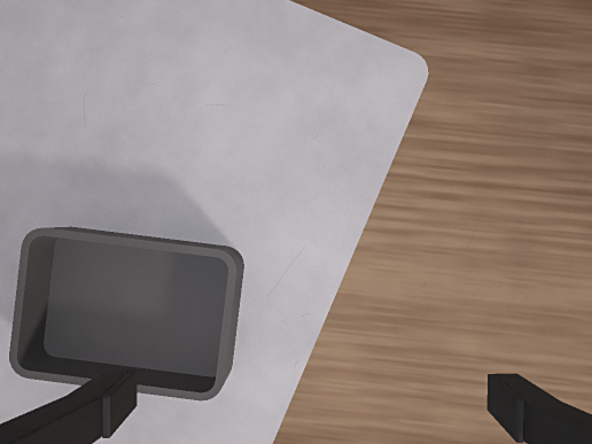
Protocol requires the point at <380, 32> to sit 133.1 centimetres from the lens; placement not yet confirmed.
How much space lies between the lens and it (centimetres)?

27.7

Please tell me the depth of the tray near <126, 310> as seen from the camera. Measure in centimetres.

28.1

